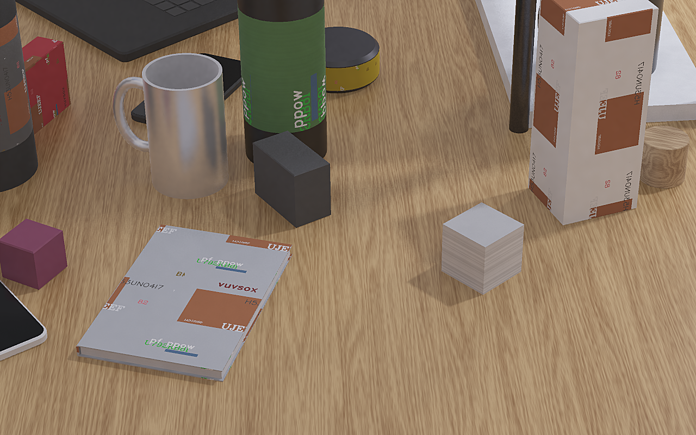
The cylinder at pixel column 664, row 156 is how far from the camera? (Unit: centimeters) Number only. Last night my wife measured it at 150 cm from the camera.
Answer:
150
